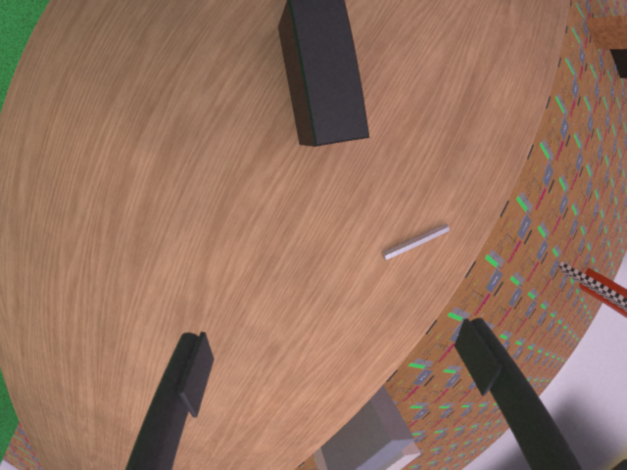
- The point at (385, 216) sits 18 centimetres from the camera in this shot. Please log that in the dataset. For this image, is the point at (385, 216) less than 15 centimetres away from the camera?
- No
